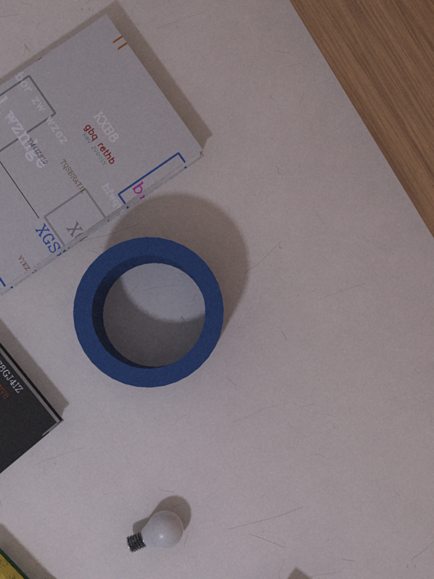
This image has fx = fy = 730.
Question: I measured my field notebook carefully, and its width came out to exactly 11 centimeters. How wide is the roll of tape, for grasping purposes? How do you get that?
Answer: Depth ~ 48.8 cm
Edges: (81, 345), (215, 278)
Size in the image = sqrt((215 - 81)**2 + (345 - 278)**2) = 150 px
Actual size = depth * size in the image / focal length = 48.8 * 150 / 730 = 10.0 cm
